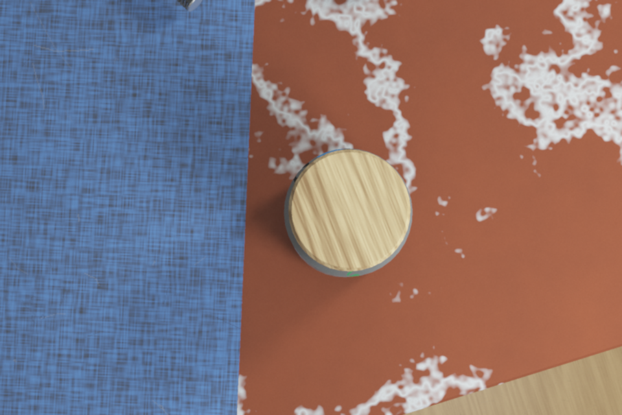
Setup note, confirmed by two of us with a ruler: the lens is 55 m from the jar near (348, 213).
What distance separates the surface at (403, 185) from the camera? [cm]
55.2 cm
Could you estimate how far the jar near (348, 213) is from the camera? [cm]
About 54.9 cm, going by the photo. Is 55 m a typo?
